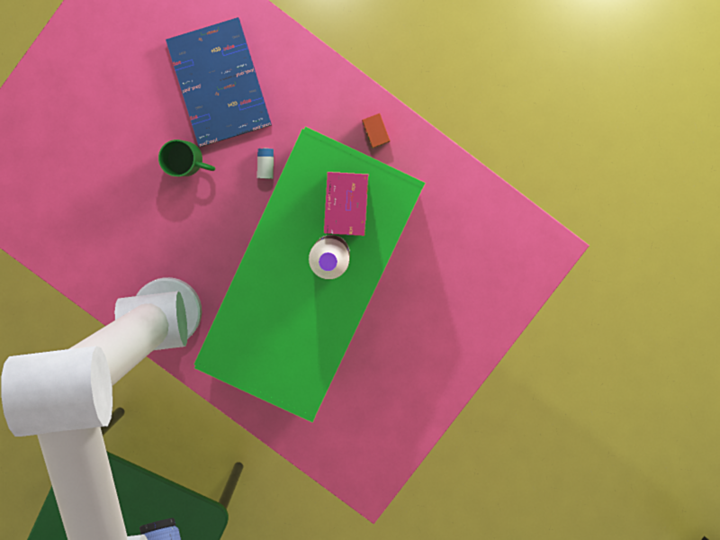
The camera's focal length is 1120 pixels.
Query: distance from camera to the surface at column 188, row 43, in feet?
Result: 7.4 ft.
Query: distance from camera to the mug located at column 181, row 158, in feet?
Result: 7.6 ft.
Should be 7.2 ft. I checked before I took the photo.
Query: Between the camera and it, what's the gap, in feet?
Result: 7.2 ft.
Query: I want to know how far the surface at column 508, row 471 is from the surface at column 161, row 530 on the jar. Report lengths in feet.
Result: 4.7 ft.
